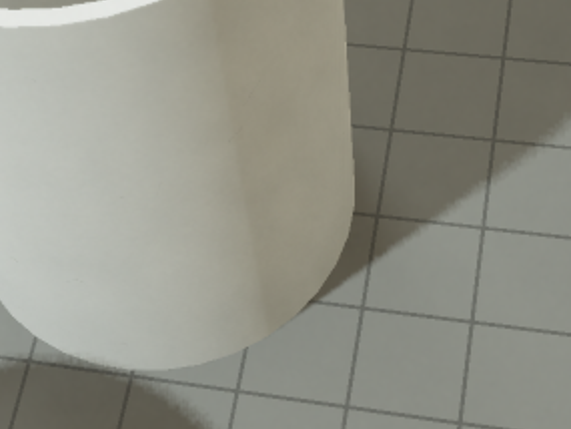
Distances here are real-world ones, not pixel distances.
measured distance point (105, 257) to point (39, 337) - 0.051 metres
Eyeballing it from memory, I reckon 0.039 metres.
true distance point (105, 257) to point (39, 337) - 0.051 metres
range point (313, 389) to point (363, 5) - 0.095 metres
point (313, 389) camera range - 0.303 metres
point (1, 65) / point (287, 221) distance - 0.077 metres
